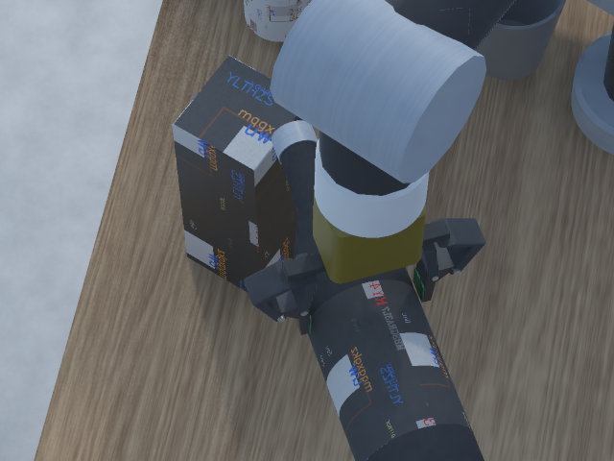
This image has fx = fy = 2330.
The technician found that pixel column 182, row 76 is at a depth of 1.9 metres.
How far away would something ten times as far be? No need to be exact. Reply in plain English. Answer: Going by the figure you gave, it's 19 metres.
